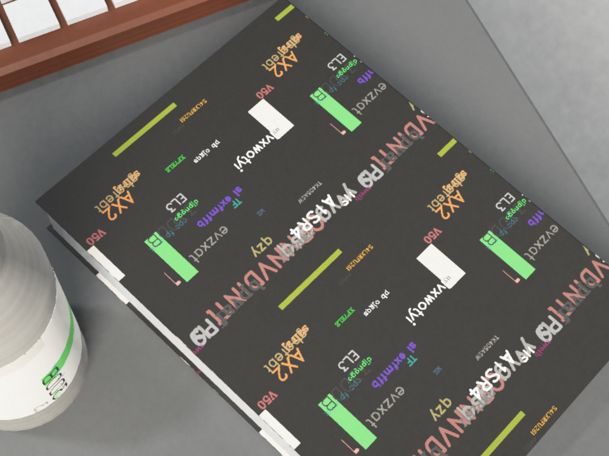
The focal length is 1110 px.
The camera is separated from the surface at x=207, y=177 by 38.5 centimeters.
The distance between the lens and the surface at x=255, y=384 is 35.5 centimeters.
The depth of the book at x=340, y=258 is 37.4 centimeters.
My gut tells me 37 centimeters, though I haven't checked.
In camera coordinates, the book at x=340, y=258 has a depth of 37.4 centimeters.
